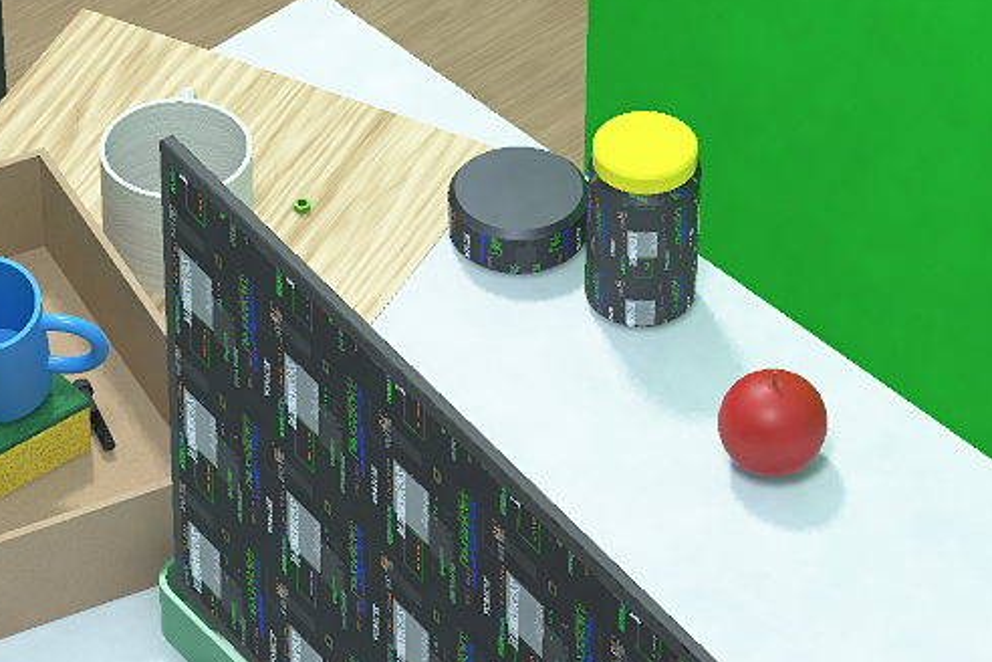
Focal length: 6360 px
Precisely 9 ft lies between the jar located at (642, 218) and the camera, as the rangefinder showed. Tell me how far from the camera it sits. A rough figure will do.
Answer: The camera is separated from the jar located at (642, 218) by 9 ft.
